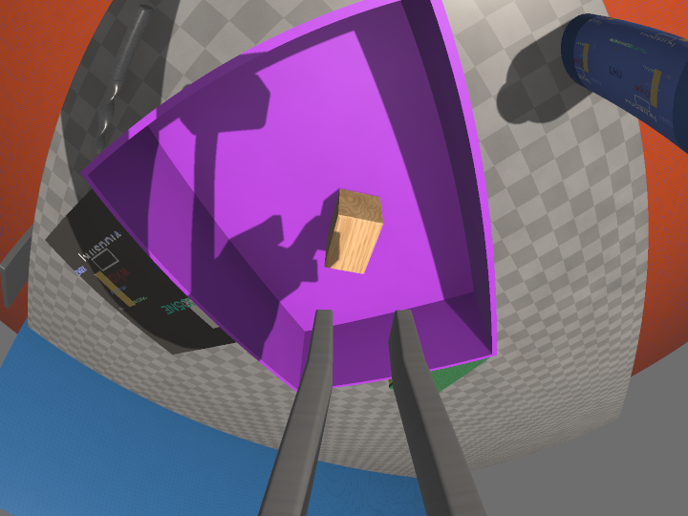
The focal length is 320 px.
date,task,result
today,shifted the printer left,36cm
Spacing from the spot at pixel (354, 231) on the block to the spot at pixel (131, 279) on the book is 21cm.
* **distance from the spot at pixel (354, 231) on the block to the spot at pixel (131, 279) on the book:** 21cm.
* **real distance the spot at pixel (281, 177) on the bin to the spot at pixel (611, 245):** 32cm.
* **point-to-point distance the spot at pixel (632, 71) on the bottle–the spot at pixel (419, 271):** 22cm.
